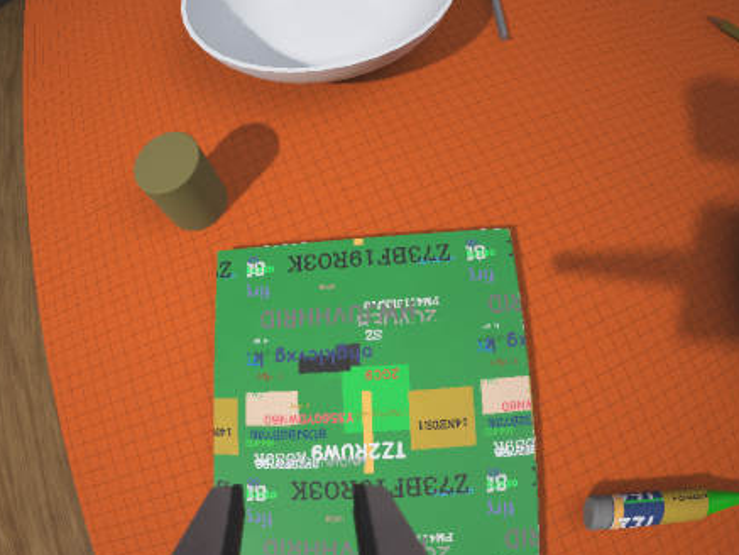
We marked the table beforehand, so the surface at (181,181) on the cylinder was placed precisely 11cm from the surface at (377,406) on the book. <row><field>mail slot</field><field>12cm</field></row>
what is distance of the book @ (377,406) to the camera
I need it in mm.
183 mm
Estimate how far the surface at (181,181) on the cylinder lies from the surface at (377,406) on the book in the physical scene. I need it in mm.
110 mm
